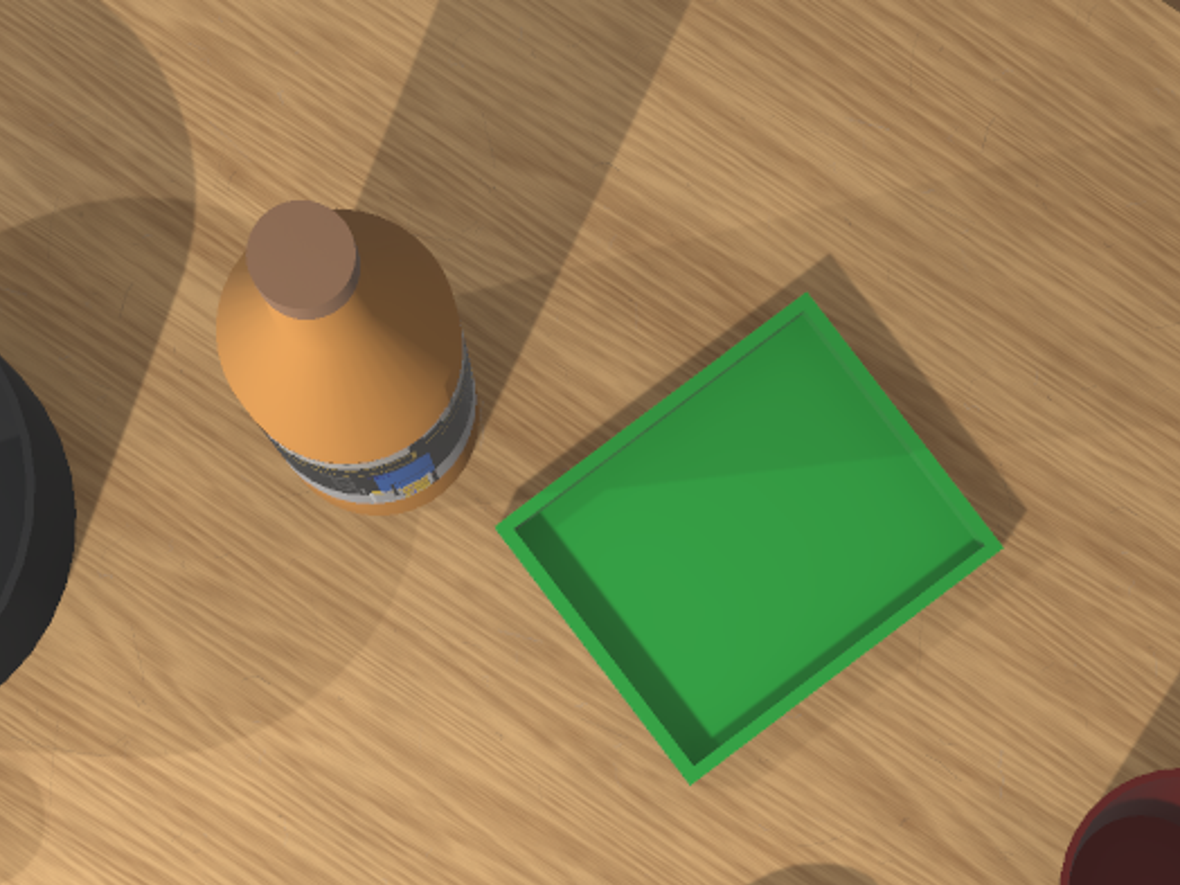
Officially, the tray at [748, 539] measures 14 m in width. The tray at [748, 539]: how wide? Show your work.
14 m can't be right, so I'll go by the picture.
Depth: about 106.8 cm
Opposite edges: (593, 655), (904, 419)
Apparent size = sqrt((904 - 593)^2 + (655 - 419)^2) = 390 px
Focal length: about 2870 px
True size = depth * apparent size / focal length = 106.8 * 390 / 2870 = 14.5 cm
